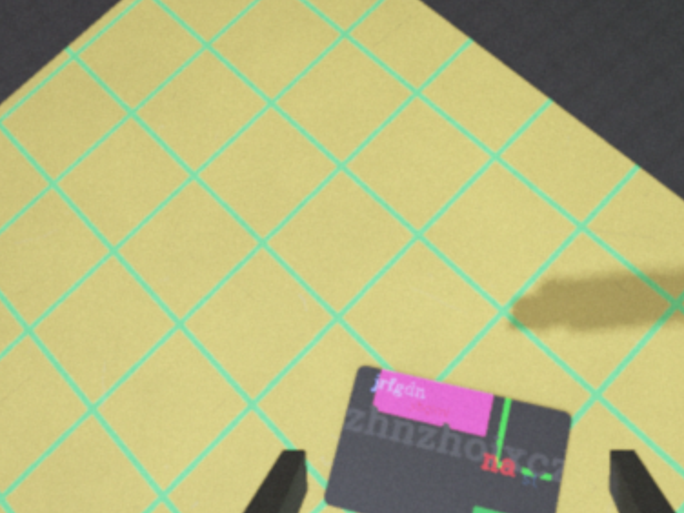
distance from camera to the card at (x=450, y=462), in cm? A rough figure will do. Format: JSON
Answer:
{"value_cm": 25}
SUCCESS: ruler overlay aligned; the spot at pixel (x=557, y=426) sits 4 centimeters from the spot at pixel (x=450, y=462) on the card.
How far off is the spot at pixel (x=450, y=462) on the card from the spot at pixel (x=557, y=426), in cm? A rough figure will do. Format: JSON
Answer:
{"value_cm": 4}
